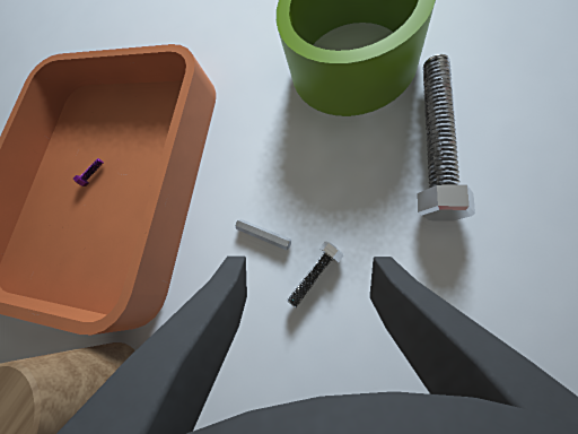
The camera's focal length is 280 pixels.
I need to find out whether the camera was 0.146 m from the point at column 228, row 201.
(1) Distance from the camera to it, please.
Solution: 0.201 m
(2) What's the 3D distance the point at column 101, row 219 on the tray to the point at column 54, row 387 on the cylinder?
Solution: 0.125 m
